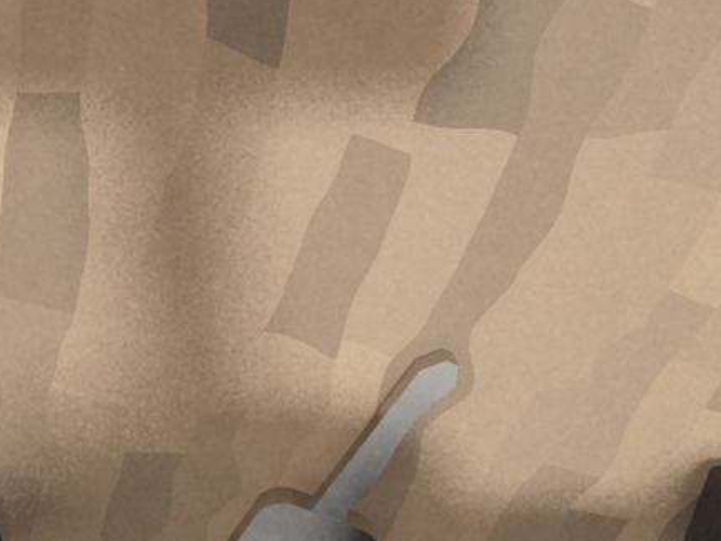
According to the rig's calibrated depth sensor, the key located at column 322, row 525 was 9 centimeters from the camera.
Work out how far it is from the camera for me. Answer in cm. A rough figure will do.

9 centimeters

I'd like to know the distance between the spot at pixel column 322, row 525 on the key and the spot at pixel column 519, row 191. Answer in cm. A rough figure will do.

about 5 centimeters

